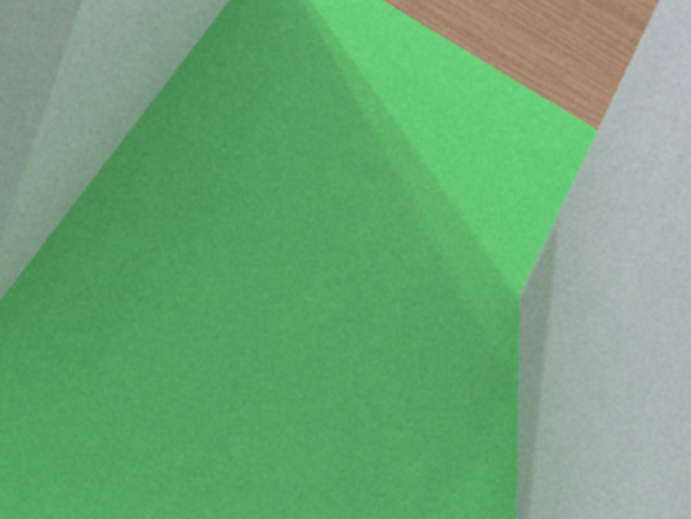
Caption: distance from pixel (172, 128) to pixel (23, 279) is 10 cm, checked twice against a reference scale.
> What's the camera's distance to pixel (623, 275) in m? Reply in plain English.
Depth: 1.069 meters.
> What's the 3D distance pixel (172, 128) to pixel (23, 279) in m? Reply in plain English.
From what you told me, 0.1 meters.
